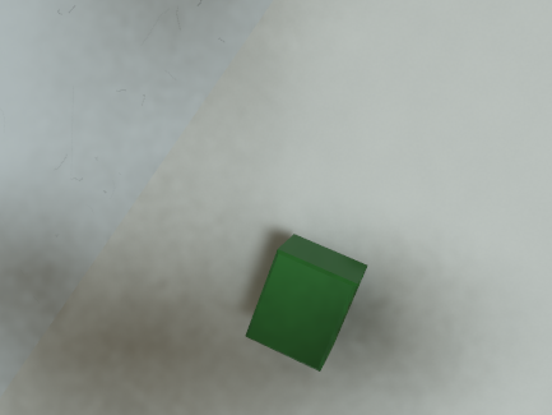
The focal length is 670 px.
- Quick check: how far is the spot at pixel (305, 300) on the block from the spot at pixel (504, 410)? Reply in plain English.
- Straight-line distance, the spot at pixel (305, 300) on the block to the spot at pixel (504, 410): 7.8 centimeters.
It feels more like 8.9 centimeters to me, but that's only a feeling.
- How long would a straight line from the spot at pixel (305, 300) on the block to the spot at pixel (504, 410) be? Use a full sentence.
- The direct distance between the spot at pixel (305, 300) on the block and the spot at pixel (504, 410) works out to 7.8 centimeters.
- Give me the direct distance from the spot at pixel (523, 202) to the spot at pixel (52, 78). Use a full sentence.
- A string stretched from the spot at pixel (523, 202) to the spot at pixel (52, 78) would measure 17.1 centimeters.
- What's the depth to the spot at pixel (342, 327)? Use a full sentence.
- The distance from the camera to the spot at pixel (342, 327) is 23.8 centimeters.
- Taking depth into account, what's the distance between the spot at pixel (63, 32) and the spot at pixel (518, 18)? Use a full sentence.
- Taking depth into account, the spot at pixel (63, 32) and the spot at pixel (518, 18) are 15.4 centimeters apart.
